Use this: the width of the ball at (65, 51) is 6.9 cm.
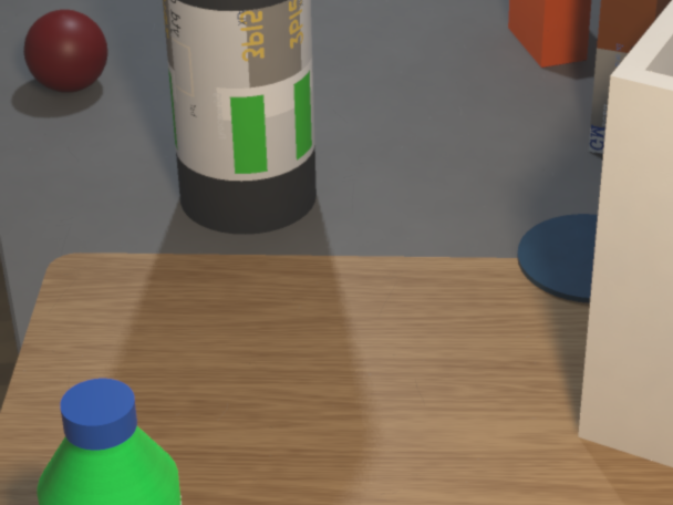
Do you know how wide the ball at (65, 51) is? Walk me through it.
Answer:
True size: about 6.9 cm, as given
There's nothing to calculate: the width is 6.9 cm.
